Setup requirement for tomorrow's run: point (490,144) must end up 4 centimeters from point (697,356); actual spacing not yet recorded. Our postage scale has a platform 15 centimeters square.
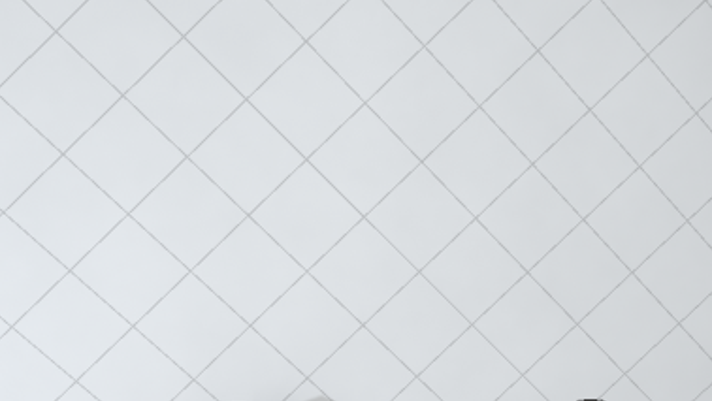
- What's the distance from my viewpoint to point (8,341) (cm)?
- Around 33 centimeters.
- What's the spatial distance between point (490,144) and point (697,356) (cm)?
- approx 17 centimeters
